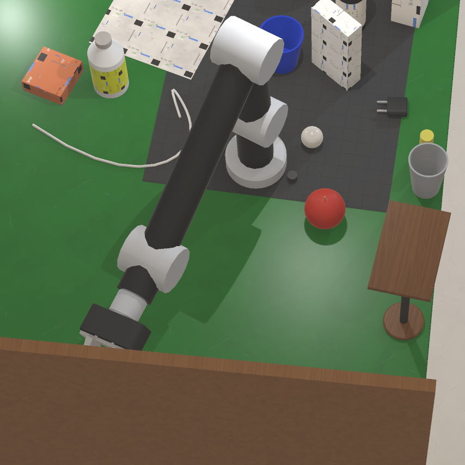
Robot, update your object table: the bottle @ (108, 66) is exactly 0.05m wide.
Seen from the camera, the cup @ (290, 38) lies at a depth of 2.7m.
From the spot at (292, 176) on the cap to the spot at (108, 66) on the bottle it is 0.3m.
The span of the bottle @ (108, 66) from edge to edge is 0.05m.
